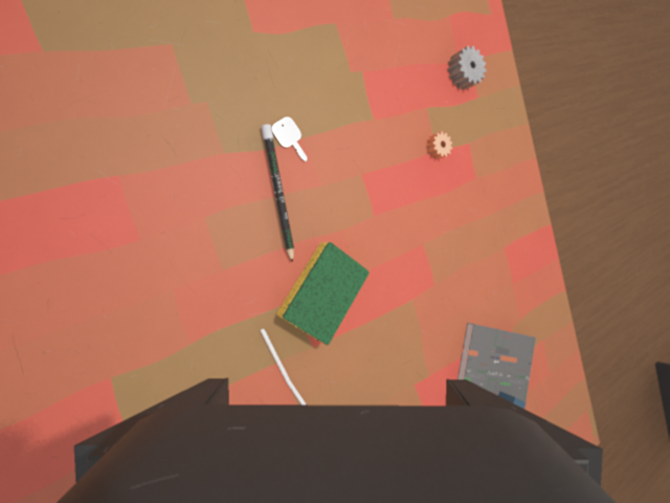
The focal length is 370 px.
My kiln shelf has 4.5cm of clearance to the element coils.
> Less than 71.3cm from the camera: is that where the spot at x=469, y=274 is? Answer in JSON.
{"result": true}
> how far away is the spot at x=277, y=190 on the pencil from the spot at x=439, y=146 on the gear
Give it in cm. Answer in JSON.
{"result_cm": 23}
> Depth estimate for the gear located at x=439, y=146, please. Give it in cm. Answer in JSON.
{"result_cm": 48.2}
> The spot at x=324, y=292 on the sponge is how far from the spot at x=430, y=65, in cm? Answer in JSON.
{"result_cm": 34.4}
